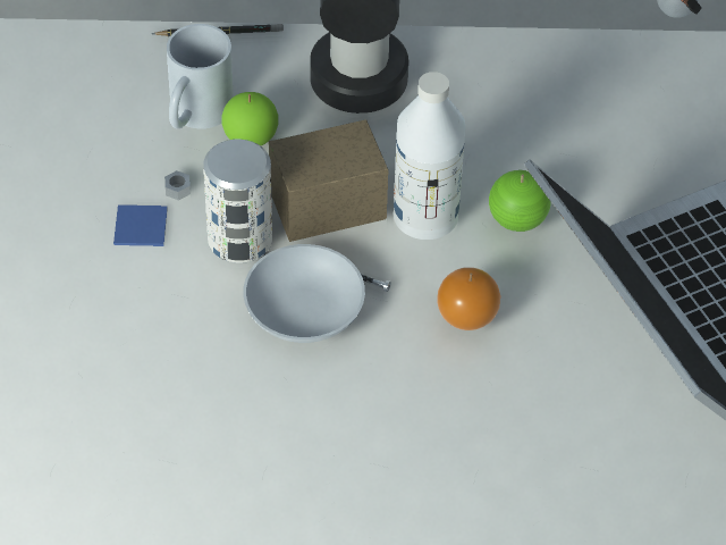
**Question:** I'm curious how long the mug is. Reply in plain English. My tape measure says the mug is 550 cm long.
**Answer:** 550 cm can't be right. It looks like about 11 cm.

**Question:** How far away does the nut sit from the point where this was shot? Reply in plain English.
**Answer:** The depth is 230 cm.

